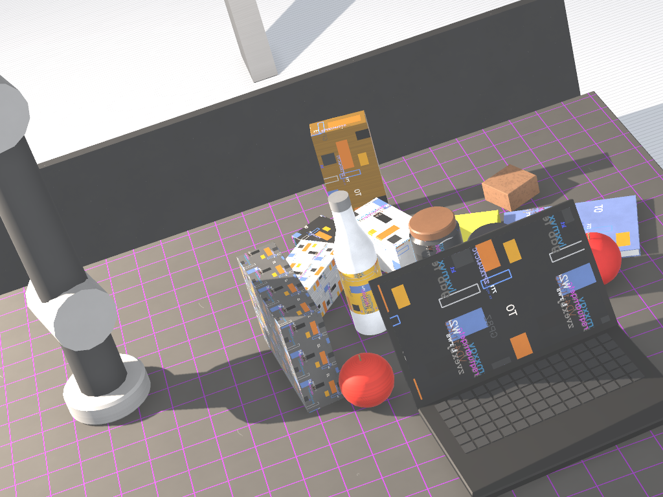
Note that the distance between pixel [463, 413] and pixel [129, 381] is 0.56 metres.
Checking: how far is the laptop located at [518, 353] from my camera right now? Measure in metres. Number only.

2.32

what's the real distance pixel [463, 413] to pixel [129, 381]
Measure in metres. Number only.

0.56

